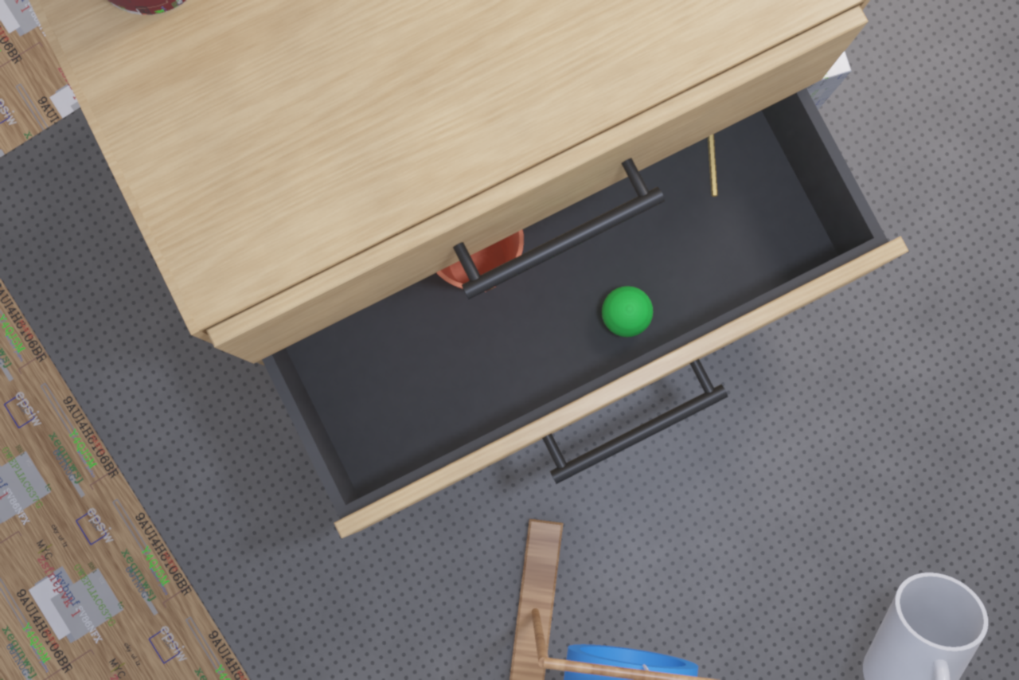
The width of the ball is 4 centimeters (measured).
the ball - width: 4 centimeters.
